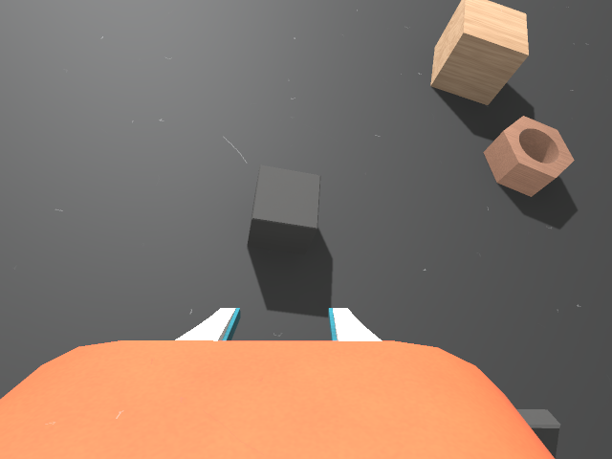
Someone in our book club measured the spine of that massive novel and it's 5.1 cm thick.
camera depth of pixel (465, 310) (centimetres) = 20.2
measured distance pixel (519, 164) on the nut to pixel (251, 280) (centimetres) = 16
